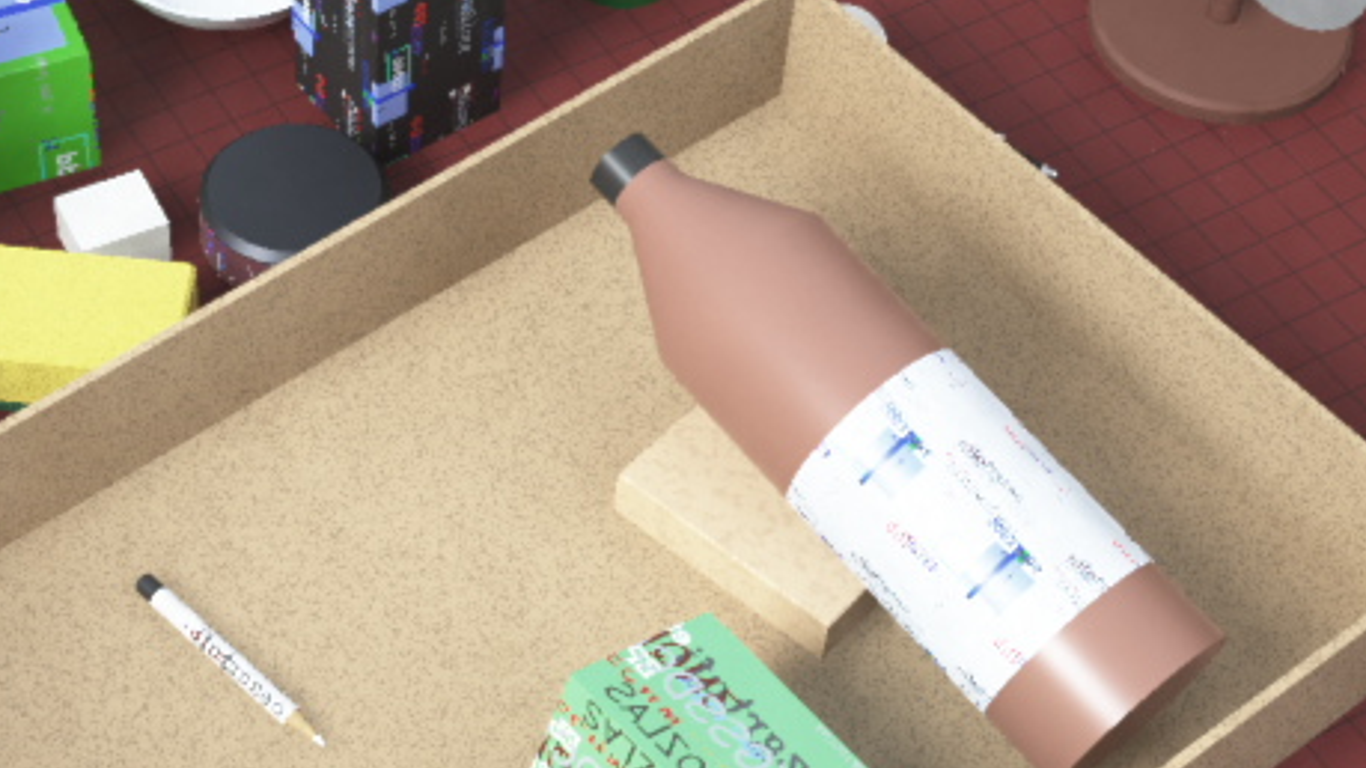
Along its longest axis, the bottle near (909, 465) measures 31.4 cm.
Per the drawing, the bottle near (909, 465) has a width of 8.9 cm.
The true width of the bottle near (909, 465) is 8.9 cm.
